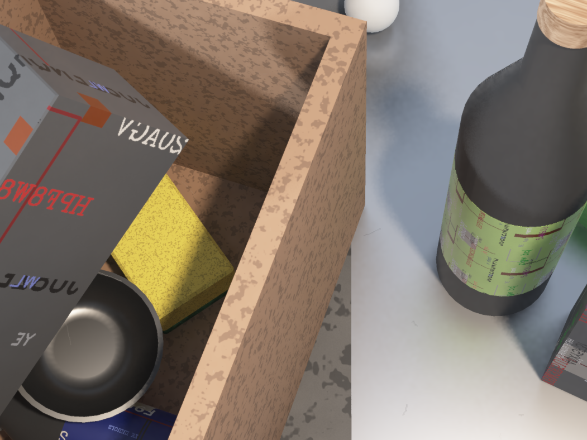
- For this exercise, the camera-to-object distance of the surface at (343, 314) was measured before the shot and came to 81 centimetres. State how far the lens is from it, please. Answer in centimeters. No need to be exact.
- 81 centimetres.
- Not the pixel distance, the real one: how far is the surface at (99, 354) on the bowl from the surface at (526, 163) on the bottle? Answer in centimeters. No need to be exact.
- About 34 centimetres.
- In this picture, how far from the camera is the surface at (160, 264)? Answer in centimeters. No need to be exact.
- About 79 centimetres.
